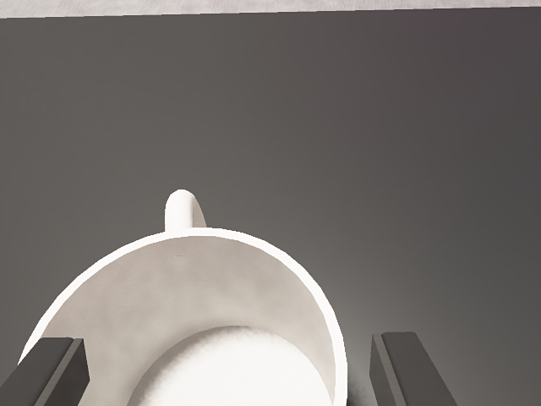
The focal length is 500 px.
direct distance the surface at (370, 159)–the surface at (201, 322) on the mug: 12.8 cm
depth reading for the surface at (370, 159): 27.2 cm
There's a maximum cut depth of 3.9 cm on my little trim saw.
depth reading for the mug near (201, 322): 21.3 cm
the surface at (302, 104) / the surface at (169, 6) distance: 136.9 cm
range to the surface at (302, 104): 30.3 cm
